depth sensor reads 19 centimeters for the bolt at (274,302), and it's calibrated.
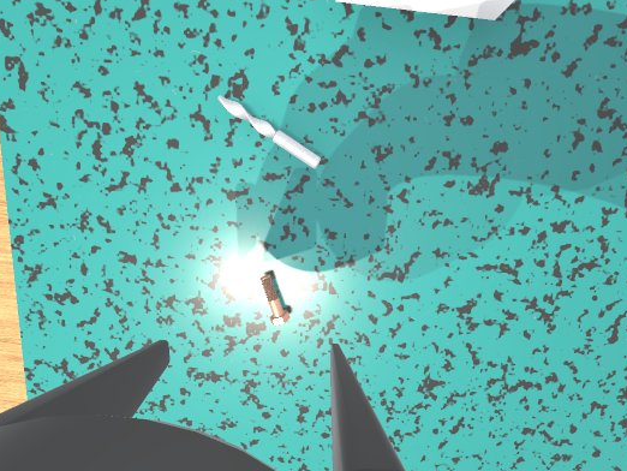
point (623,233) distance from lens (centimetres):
18
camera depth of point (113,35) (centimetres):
18
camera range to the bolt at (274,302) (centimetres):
19
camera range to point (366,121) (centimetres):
18
